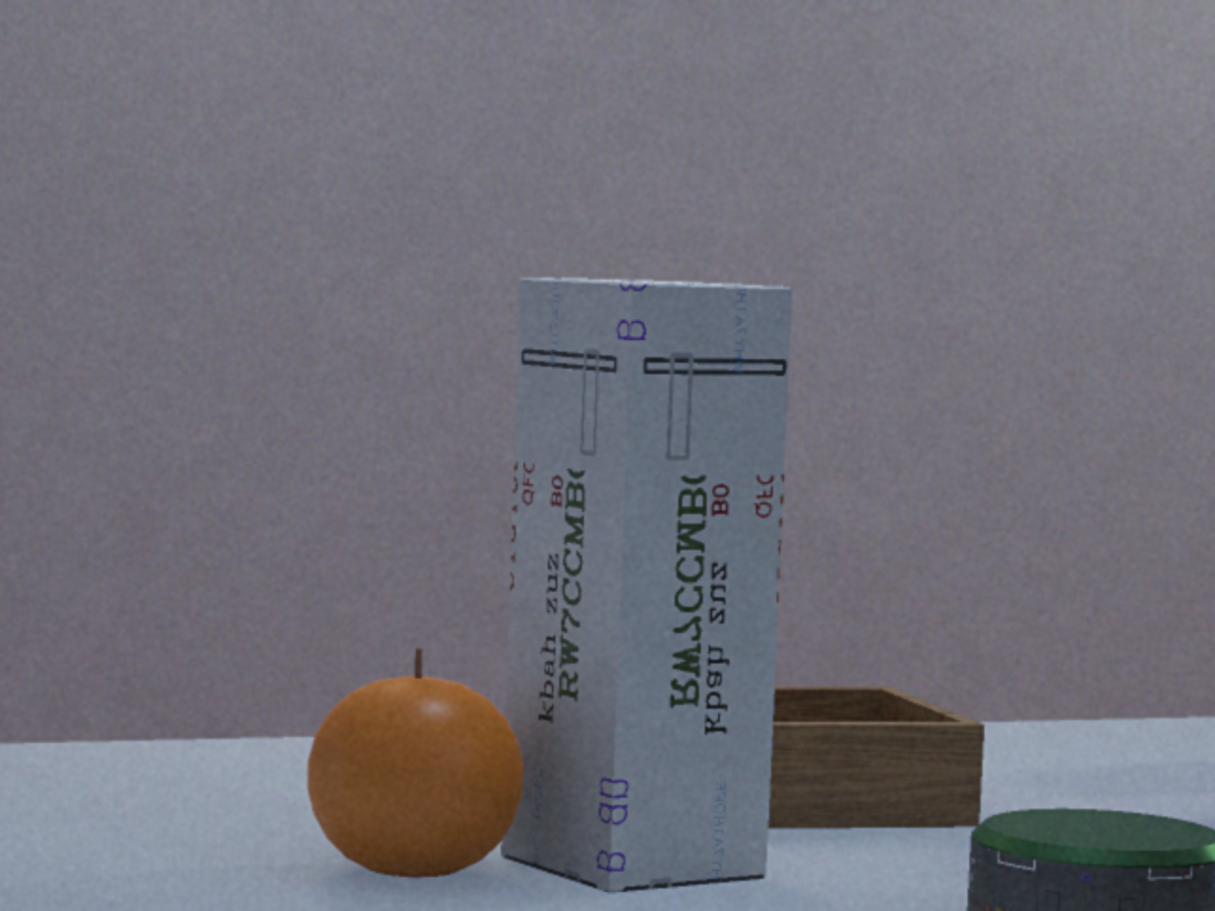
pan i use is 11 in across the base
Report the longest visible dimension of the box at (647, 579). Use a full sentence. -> Along its longest axis, the box at (647, 579) measures 8.1 in.
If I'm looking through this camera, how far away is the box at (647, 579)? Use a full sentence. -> In camera coordinates, the box at (647, 579) has a depth of 43.3 in.
